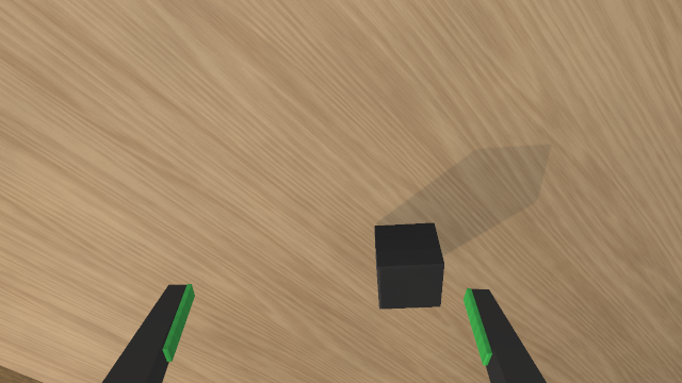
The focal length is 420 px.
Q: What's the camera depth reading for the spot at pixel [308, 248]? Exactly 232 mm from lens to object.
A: 232 mm.
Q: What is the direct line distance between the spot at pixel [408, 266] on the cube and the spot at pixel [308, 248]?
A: About 62 mm.
